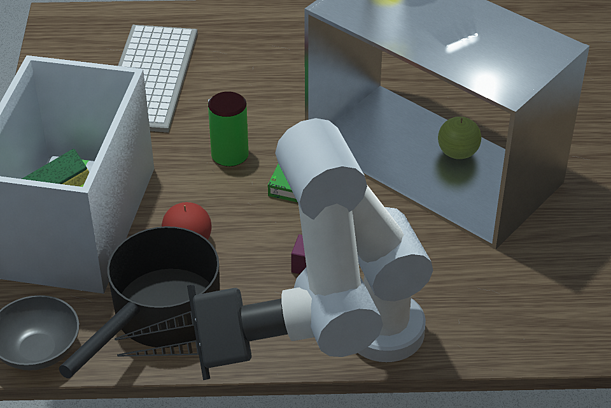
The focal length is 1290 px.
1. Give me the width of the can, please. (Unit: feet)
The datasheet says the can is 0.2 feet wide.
0.2 feet
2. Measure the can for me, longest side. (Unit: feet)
0.4 feet
